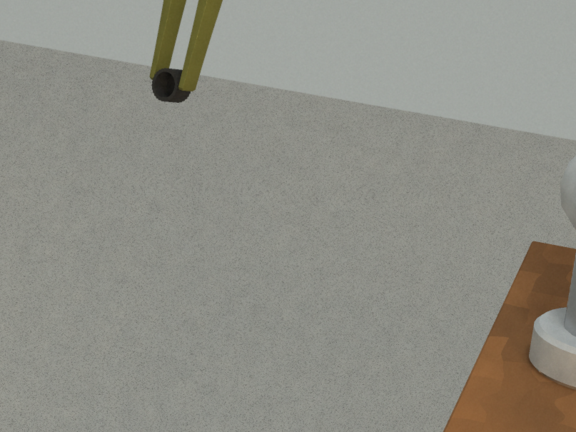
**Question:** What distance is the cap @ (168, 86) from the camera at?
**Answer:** Roughly 147cm from the viewpoint.

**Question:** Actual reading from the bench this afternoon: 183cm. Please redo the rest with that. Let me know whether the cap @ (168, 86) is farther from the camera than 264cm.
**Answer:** No.

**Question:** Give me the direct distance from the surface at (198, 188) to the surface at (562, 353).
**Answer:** 406cm

